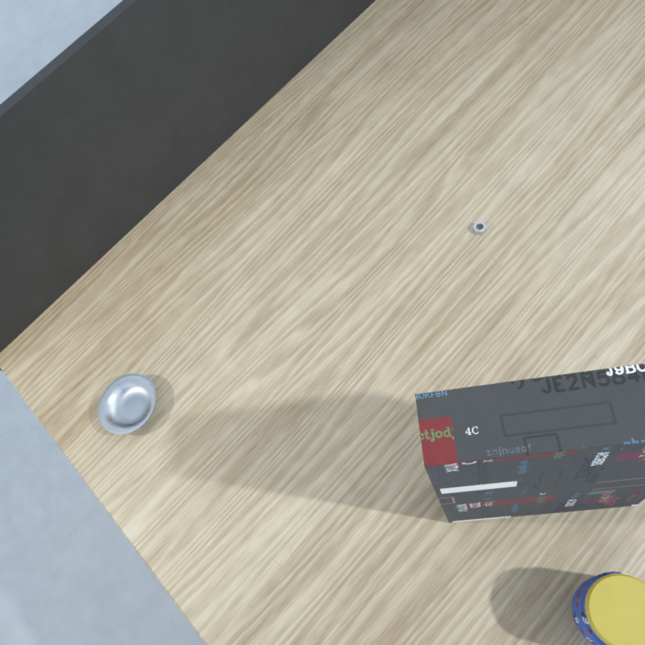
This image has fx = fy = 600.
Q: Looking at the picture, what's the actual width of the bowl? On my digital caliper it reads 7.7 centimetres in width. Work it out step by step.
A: True size: about 7.7 cm (given)
Answer: 7.7 cm
